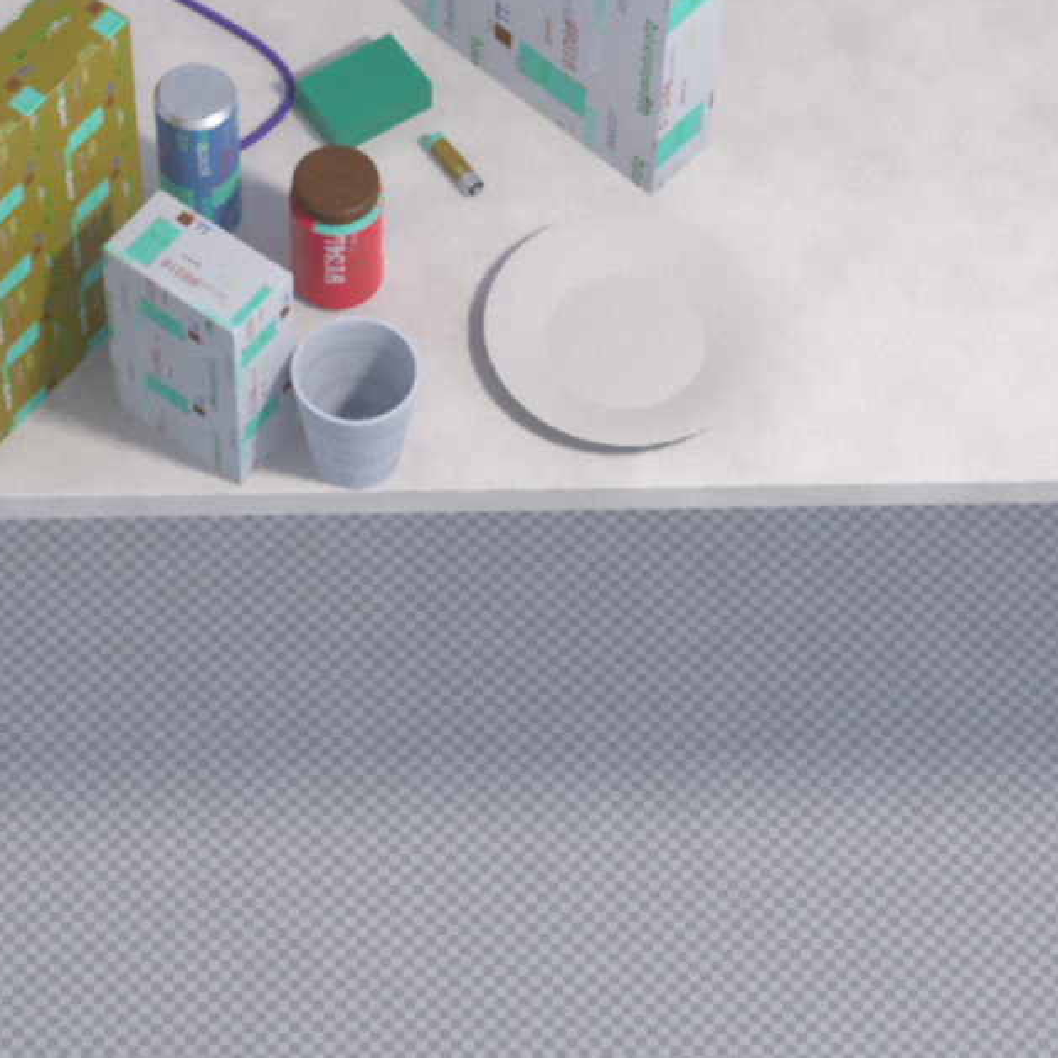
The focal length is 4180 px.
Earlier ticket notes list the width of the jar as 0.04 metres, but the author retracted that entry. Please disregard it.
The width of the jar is 0.06 metres.
